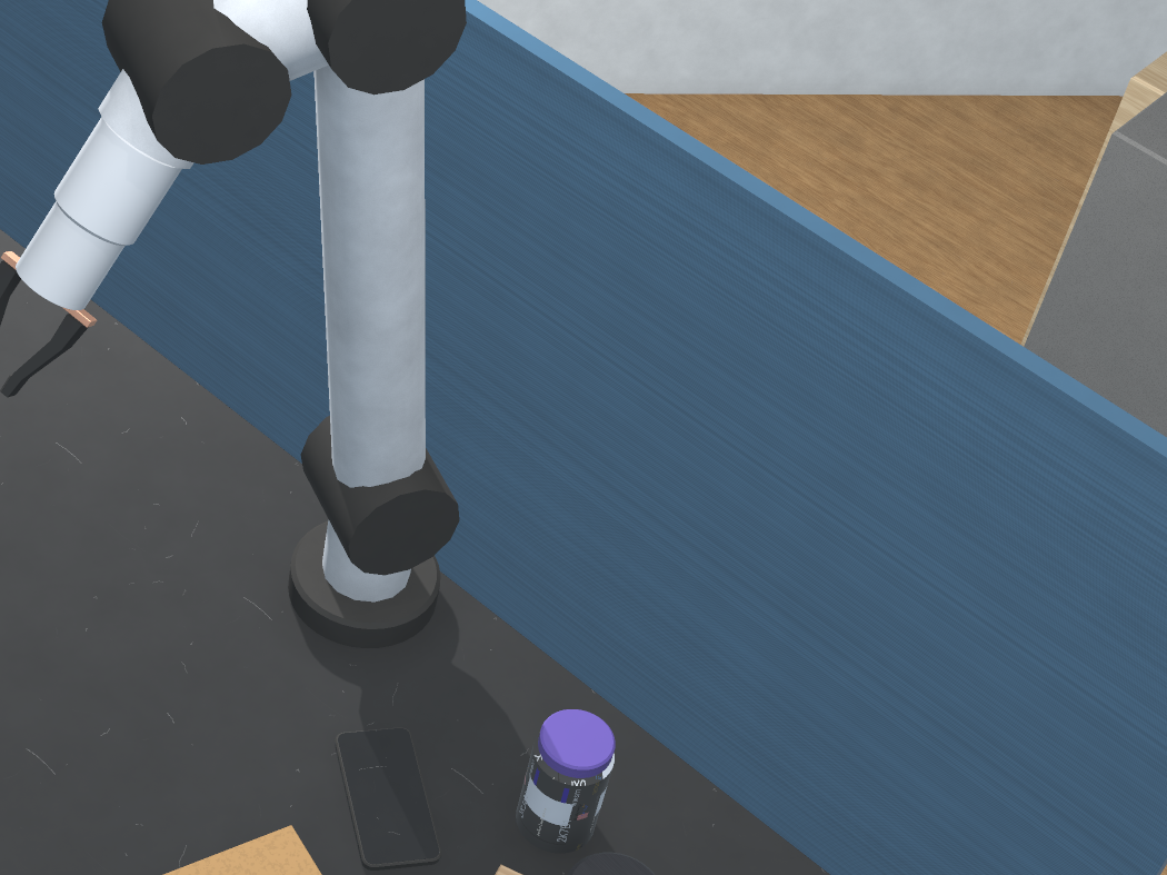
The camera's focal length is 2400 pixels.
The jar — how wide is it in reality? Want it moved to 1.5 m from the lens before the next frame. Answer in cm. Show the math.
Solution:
Distance from the camera ≈ 198.5 cm
Edges: (527, 770), (605, 792)
Apparent span = sqrt((605 - 527)^2 + (792 - 770)^2) = 81 px
Physical span = distance from the camera * apparent span / focal length = 198.5 * 81 / 2400 = 6.7 cm
